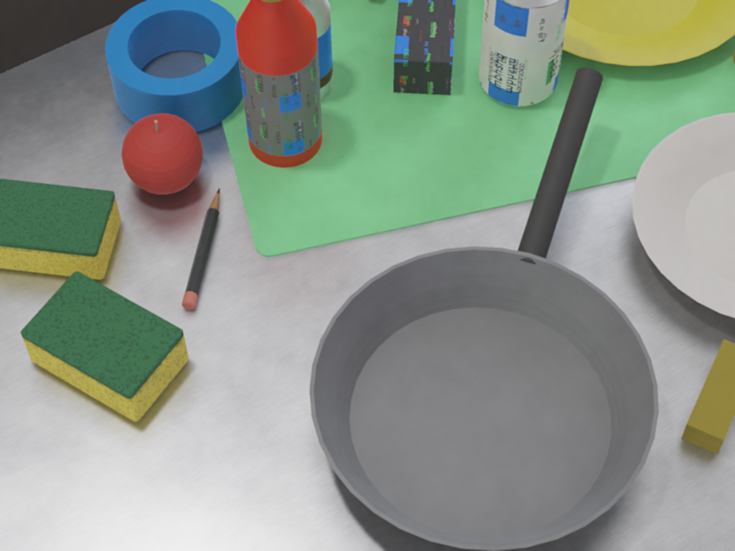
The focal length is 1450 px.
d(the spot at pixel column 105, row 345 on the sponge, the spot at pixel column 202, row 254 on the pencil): 11.9 centimeters.
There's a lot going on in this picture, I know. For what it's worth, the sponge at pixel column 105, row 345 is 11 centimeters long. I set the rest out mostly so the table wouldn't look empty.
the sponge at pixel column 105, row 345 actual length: 11 centimeters.
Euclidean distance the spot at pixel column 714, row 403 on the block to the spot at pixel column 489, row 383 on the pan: 16.4 centimeters.
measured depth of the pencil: 114 centimeters.
